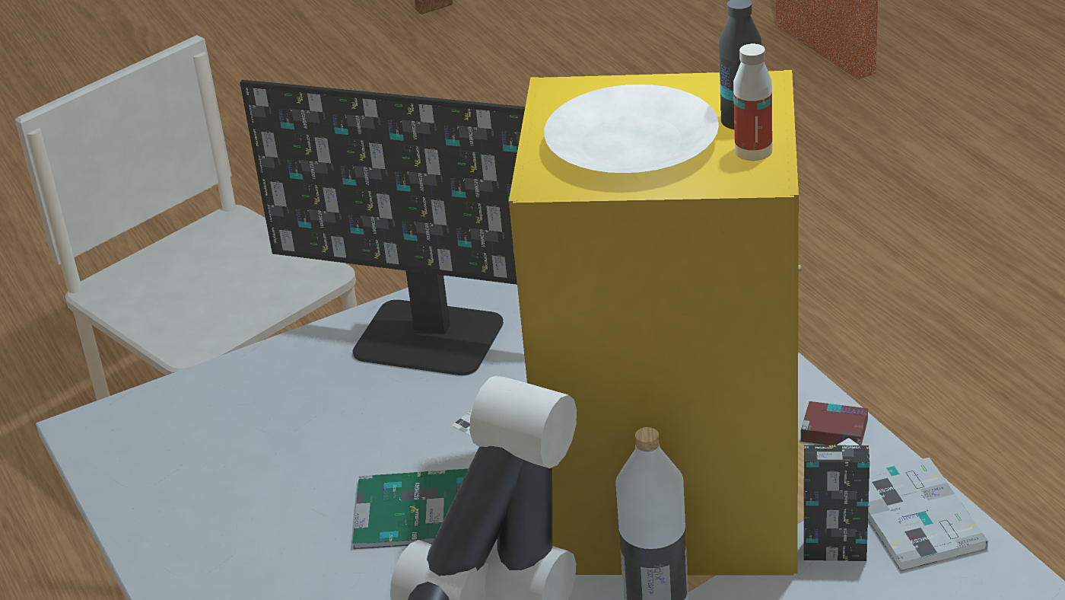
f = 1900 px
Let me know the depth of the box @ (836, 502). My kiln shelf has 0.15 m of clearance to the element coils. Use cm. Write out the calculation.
Physical span ≈ 8.6 cm
Endpoints: (804, 502), (868, 503)
Apparent span = √((868 - 804)² + (503 - 502)²) = 64 px
Distance from the camera = focal length · physical span / apparent span = 1900 · 8.6 / 64 = 255.3 cm
